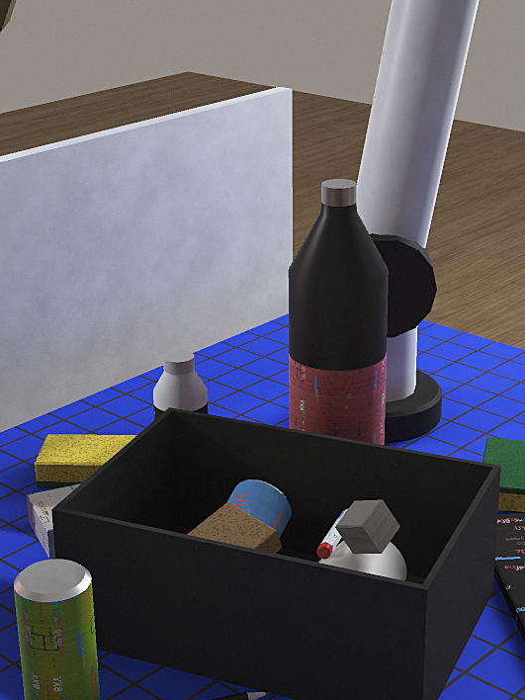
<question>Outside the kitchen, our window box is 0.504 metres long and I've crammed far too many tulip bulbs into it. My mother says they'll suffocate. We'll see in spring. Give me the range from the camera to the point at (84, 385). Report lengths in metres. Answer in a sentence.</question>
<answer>Along the camera's viewing axis, the point at (84, 385) is 1.663 metres out.</answer>
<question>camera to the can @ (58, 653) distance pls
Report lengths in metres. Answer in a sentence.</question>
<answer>The can @ (58, 653) is at a depth of 0.947 metres.</answer>
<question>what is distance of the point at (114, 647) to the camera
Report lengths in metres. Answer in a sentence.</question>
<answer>Relative to the camera, the point at (114, 647) sits at a depth of 1.095 metres.</answer>
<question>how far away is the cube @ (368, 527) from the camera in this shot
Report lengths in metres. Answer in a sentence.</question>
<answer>The cube @ (368, 527) has a depth from the camera of 1.047 metres.</answer>
